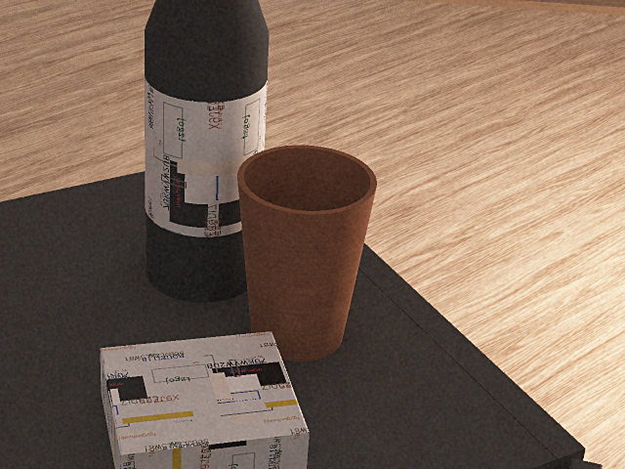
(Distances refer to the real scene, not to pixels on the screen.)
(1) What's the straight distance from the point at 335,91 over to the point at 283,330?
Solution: 142.8 centimetres
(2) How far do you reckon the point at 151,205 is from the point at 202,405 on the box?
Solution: 13.7 centimetres
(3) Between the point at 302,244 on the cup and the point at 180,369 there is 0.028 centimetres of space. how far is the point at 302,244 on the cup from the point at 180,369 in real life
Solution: 0.028 centimetres can't be right. It looks like about 7.9 centimetres.
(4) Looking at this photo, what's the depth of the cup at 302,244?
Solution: 62.8 centimetres
